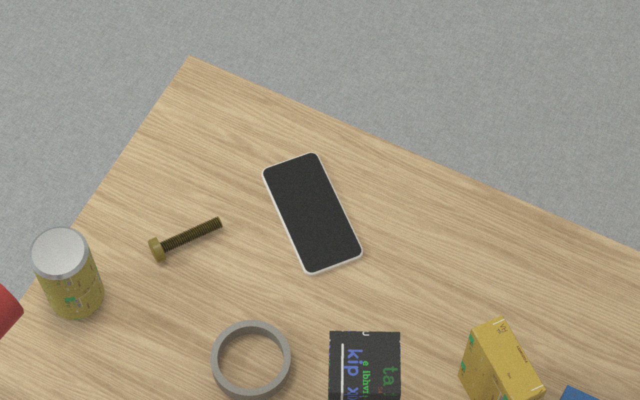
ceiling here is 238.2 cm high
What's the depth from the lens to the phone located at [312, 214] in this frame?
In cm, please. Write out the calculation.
Real size ~ 7.7 cm
Opposite edges: (283, 226), (340, 201)
Size in pixels = sqrt((340 - 283)**2 + (226 - 201)**2) = 62 px
Focal length ~ 1210 px
Depth = focal length * real size / size in pixels = 1210 * 7.7 / 62 = 150.3 cm
